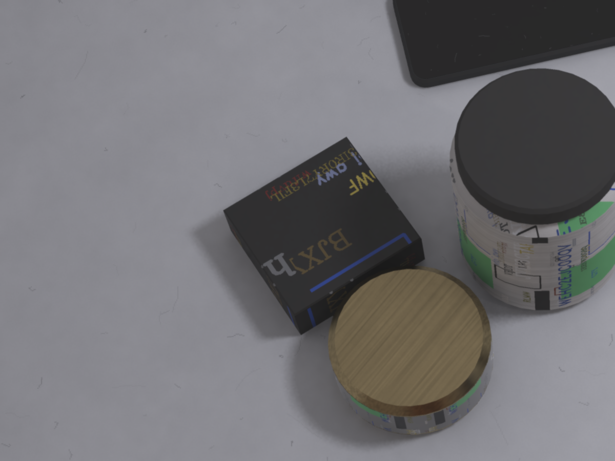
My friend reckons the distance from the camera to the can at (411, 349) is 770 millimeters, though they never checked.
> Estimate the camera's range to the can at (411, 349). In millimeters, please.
around 919 millimeters
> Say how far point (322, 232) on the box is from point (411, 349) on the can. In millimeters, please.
around 88 millimeters
